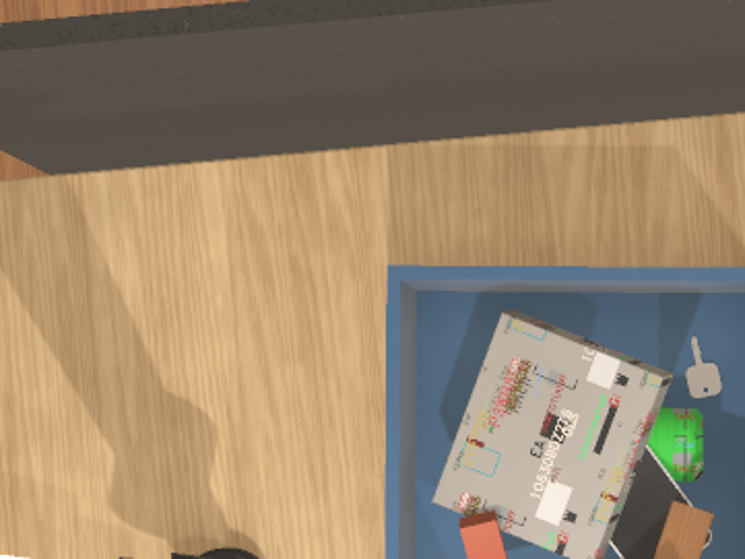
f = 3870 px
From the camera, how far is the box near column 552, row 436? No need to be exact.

304cm.

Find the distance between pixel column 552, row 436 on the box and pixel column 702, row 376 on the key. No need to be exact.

19cm.

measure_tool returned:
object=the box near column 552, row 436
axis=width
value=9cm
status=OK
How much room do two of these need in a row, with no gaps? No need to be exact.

18cm.

